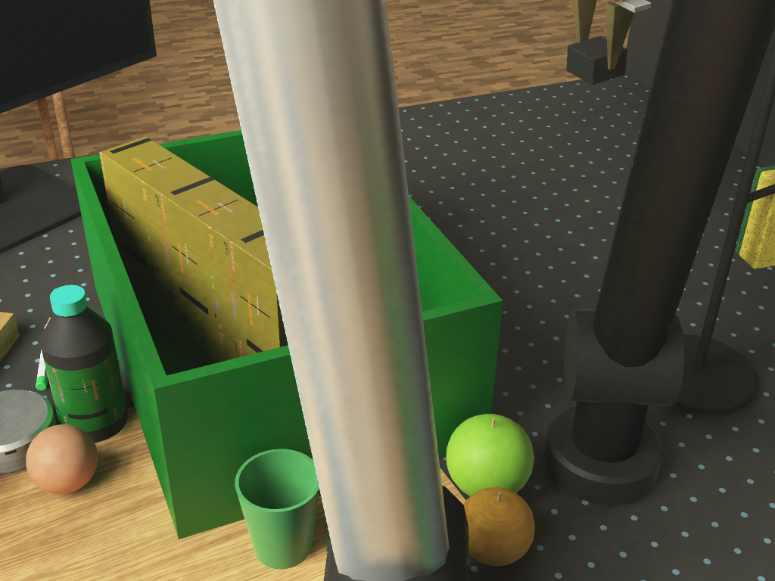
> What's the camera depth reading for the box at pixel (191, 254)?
92.8 cm
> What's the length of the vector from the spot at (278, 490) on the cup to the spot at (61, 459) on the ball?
19 cm
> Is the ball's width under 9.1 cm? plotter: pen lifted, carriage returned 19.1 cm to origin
Yep
